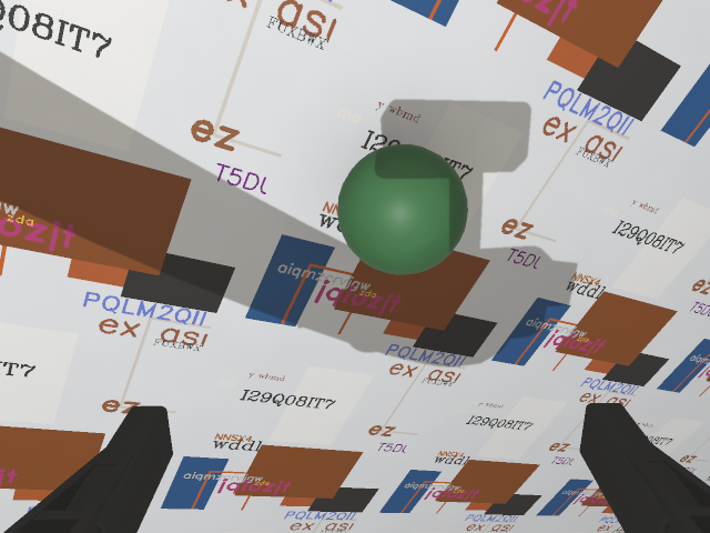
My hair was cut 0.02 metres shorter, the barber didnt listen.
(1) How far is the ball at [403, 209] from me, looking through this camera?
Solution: ~0.23 metres
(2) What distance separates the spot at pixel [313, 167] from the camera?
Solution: ~0.26 metres
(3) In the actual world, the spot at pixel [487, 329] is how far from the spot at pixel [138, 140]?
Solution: ~0.23 metres
